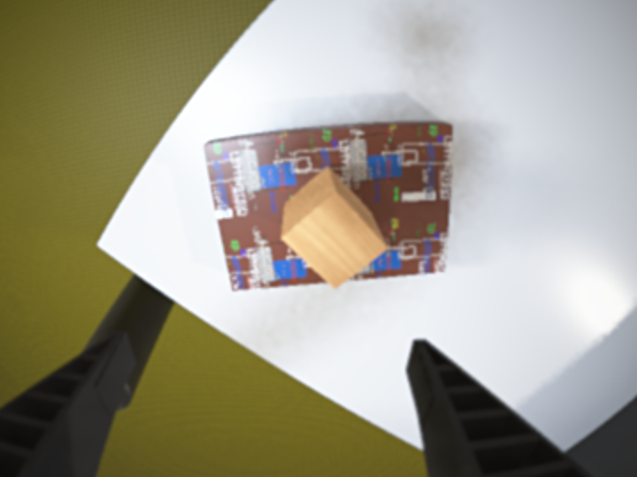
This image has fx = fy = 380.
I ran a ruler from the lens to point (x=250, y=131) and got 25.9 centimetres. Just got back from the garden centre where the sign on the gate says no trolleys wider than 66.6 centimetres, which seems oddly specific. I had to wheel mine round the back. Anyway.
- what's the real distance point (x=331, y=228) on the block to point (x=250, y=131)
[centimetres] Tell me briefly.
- I get 10.3 centimetres.
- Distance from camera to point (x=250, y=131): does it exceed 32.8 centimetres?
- No.
